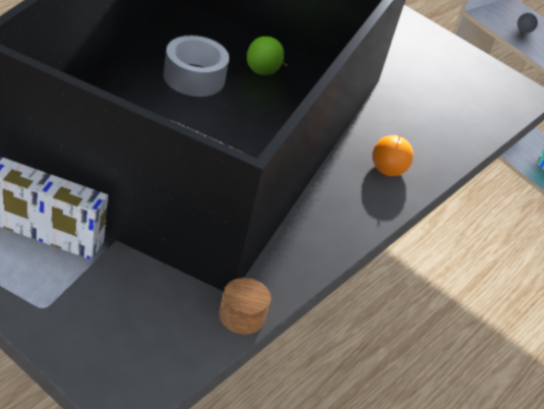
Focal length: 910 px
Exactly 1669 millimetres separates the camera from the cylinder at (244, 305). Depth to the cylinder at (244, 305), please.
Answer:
1669 millimetres.
